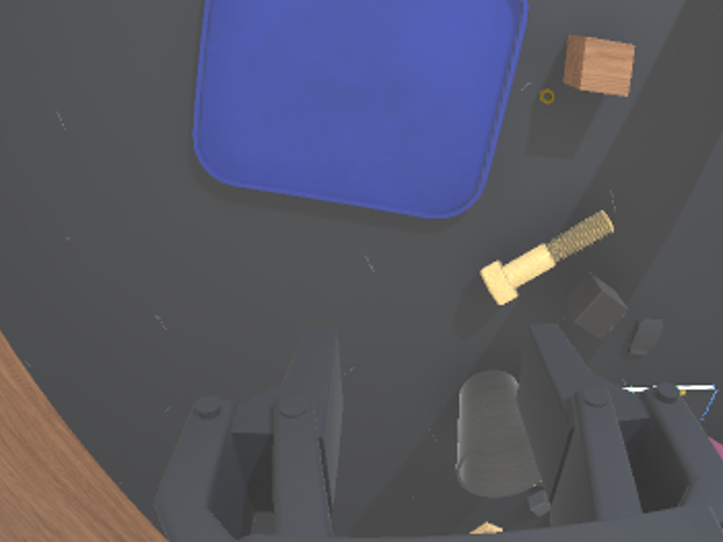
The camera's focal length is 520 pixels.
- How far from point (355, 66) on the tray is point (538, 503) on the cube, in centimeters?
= 48.4
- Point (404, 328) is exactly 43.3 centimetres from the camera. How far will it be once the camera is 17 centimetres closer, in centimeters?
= 26.3
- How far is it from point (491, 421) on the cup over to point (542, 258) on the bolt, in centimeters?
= 13.2
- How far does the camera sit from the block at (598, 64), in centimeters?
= 29
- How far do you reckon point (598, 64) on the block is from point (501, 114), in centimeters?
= 7.6
